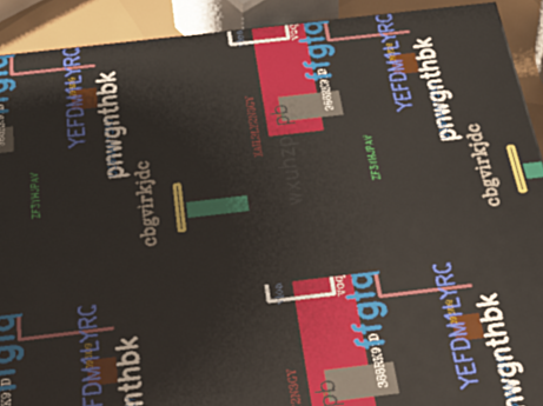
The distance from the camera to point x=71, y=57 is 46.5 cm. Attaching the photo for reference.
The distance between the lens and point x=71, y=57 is 46.5 cm.
